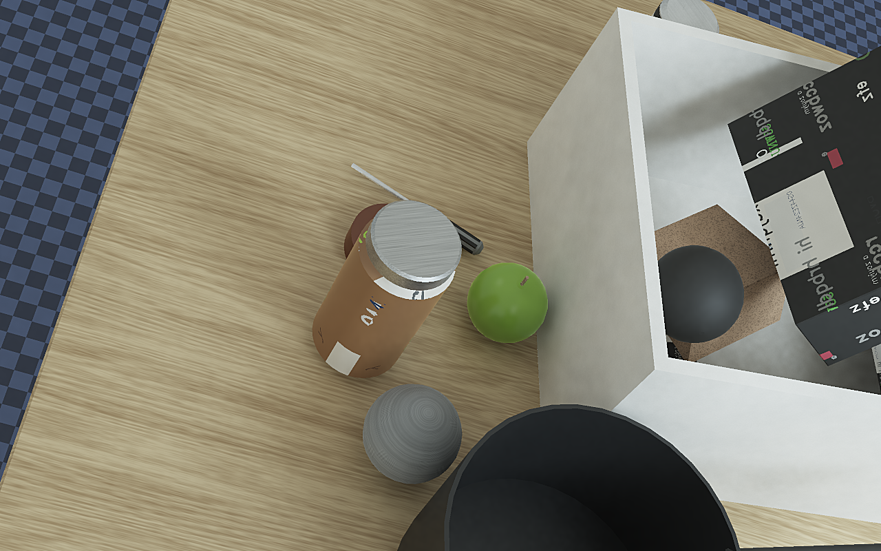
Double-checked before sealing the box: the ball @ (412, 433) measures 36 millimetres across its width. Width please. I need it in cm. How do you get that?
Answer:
True size = 3.6 cm (from the question)
No estimate is needed, so the answer is 3.6 cm.
